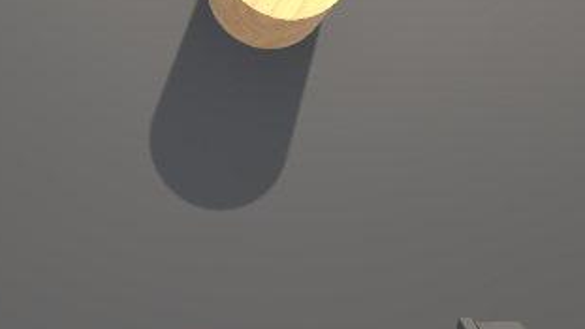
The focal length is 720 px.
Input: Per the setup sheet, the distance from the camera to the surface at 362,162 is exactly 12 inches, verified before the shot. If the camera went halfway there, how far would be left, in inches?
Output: 6 inches.
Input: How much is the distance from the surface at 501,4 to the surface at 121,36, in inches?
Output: Roughly 6.5 inches.
